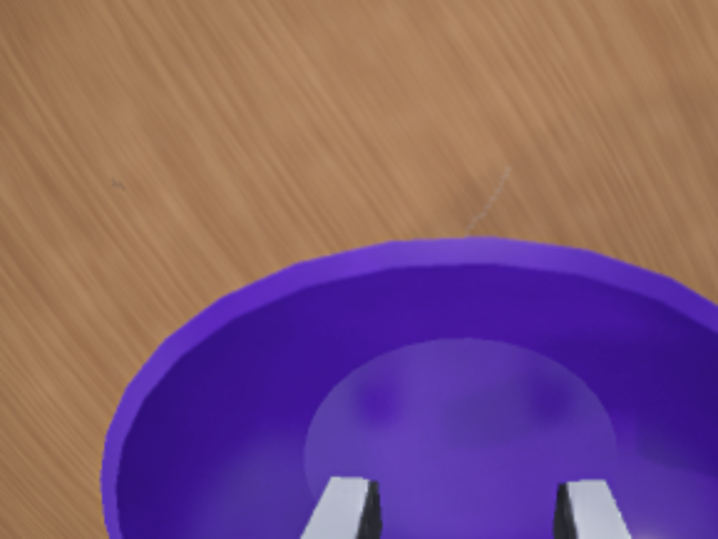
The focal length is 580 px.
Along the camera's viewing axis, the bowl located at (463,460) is 113 mm out.
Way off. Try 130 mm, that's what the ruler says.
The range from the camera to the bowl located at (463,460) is 130 mm.
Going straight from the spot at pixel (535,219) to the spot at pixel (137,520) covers 103 mm.
